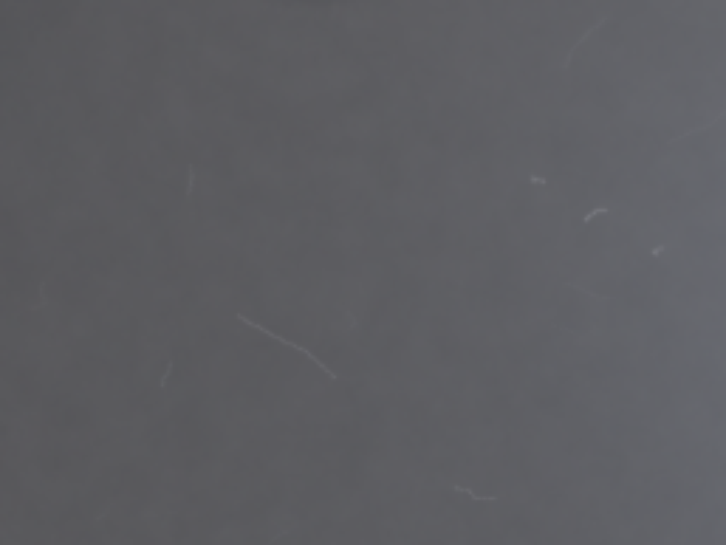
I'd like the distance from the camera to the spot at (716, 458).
25.5 centimetres.
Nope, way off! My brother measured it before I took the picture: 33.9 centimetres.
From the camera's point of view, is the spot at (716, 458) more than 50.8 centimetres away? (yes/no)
No.
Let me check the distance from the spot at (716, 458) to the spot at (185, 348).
19.4 centimetres.
